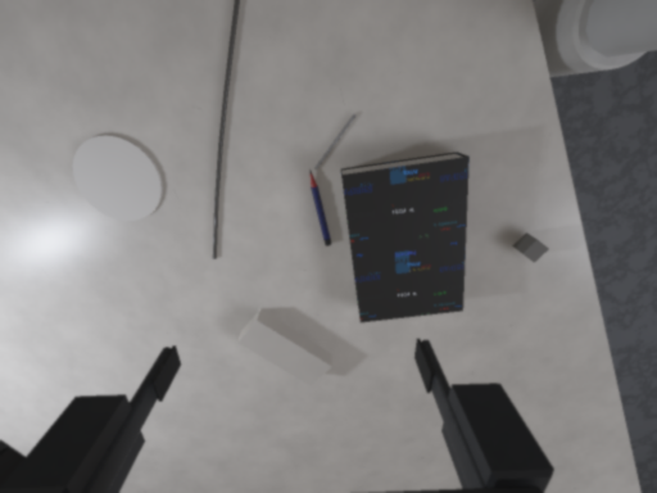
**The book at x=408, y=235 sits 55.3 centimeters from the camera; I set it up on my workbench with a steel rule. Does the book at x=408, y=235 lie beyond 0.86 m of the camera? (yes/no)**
No.

